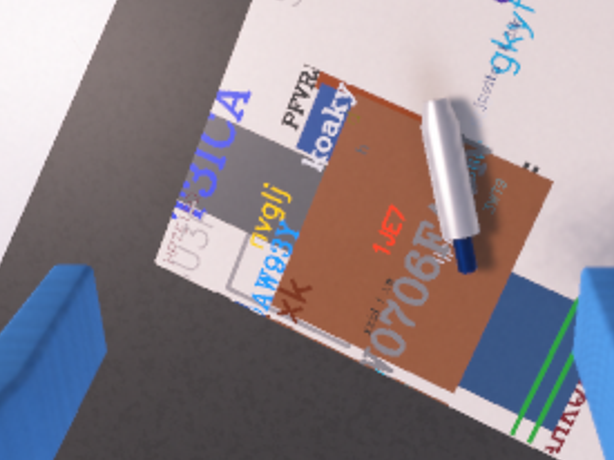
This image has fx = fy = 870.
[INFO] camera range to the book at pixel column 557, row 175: 23.6 centimetres
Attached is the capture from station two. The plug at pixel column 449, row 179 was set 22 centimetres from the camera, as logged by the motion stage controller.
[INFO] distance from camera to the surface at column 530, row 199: 22.5 centimetres
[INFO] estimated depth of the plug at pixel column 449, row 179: 22 centimetres
